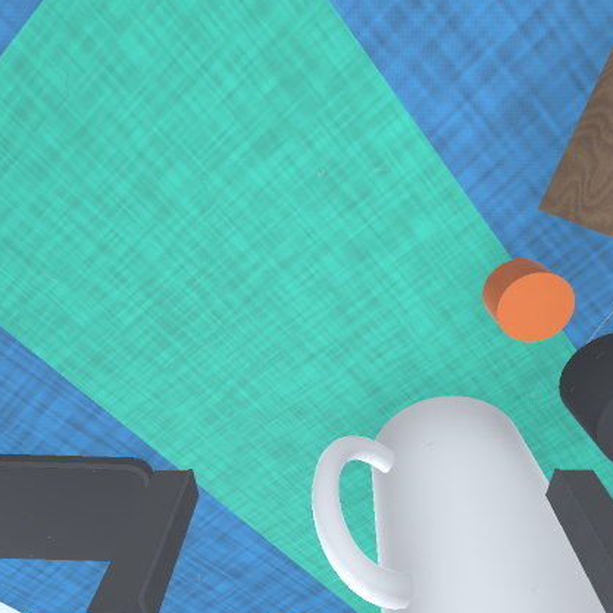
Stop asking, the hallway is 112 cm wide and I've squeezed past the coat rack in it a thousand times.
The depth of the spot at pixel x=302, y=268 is 17 cm.
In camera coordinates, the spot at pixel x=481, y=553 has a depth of 12 cm.
